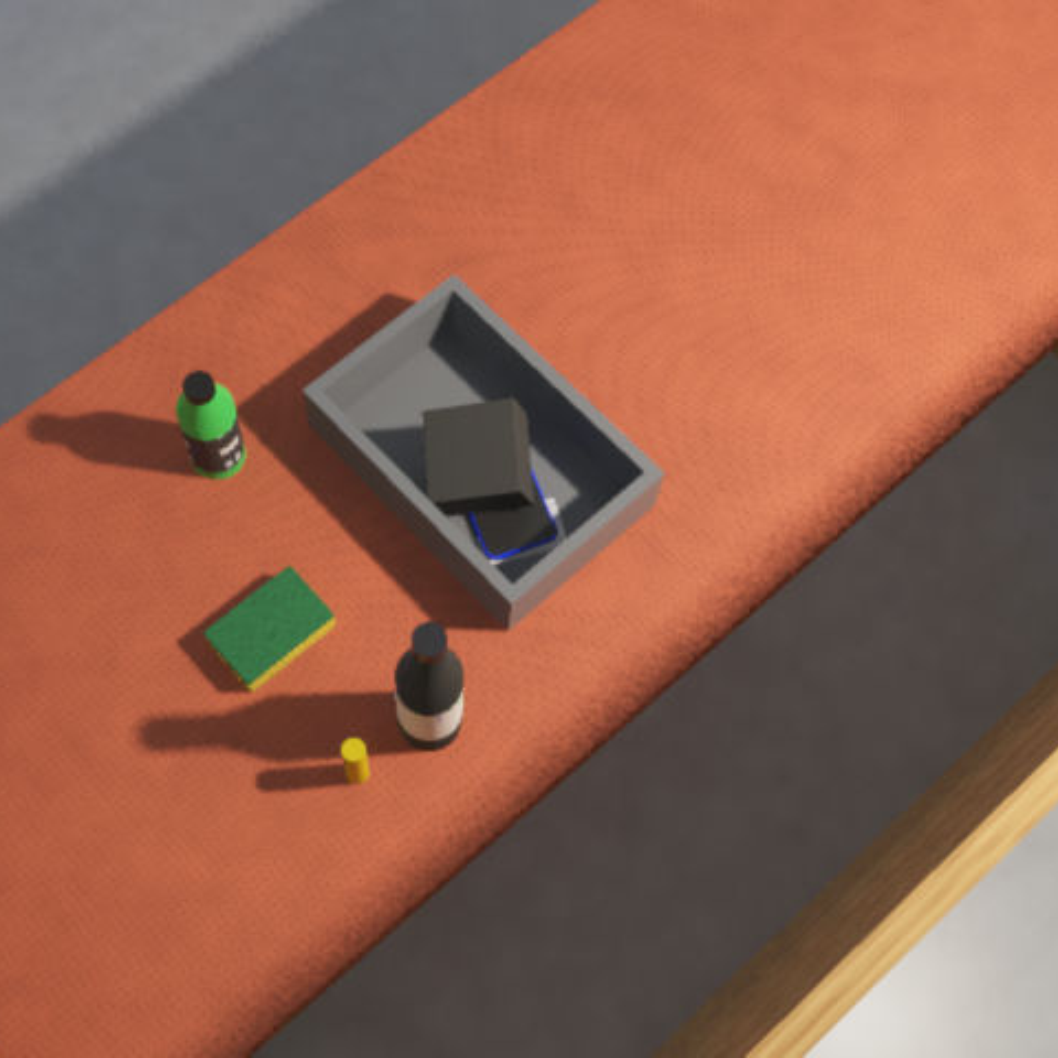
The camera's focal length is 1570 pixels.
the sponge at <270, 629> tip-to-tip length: 11 cm.
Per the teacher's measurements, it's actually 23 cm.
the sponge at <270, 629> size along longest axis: 23 cm.
